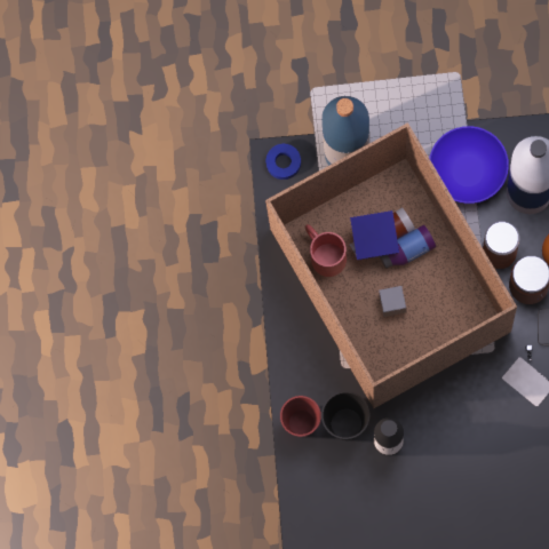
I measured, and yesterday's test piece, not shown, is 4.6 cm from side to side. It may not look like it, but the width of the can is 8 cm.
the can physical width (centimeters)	8
